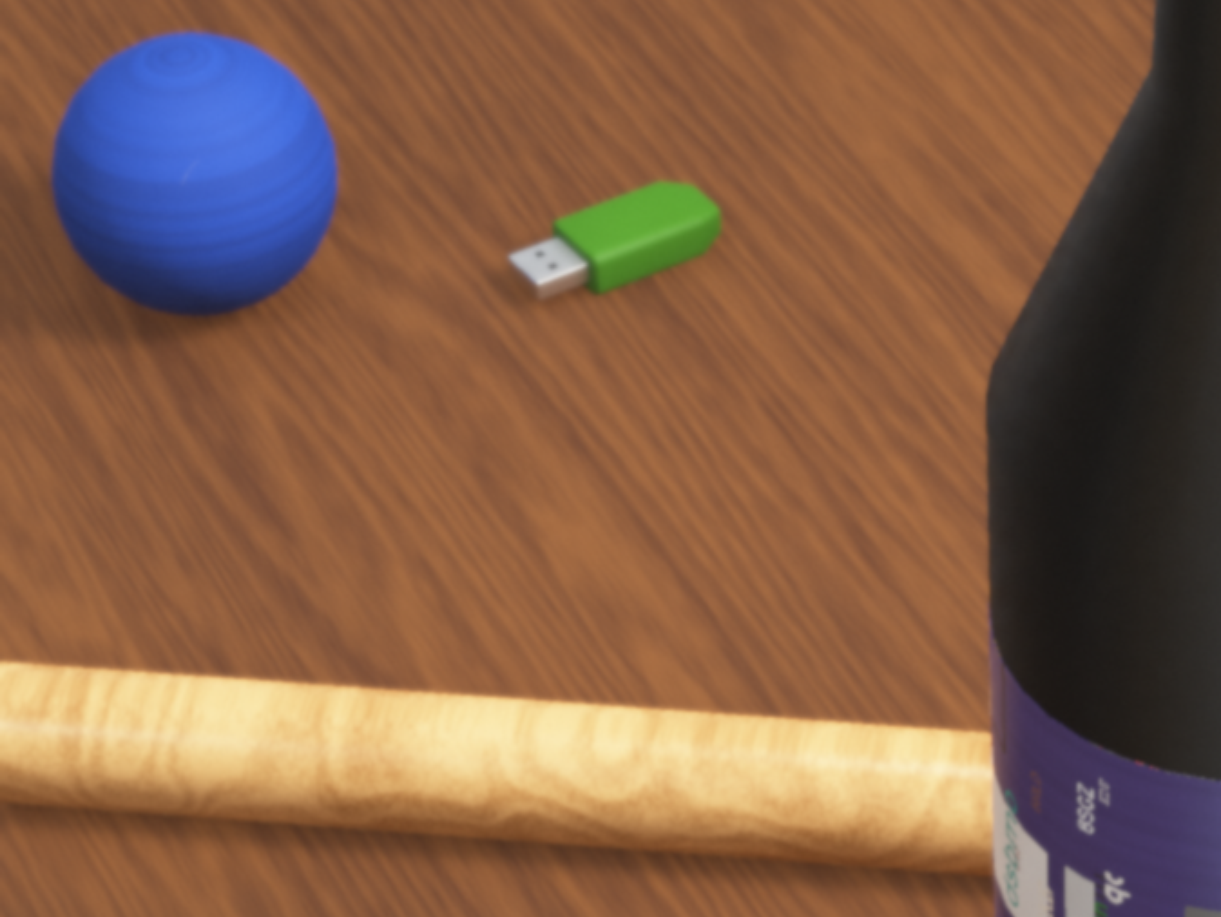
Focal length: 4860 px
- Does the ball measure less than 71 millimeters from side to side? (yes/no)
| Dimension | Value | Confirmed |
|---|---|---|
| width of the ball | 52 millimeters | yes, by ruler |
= Yes
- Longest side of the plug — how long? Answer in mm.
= 42
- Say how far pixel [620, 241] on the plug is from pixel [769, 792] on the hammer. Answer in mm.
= 176
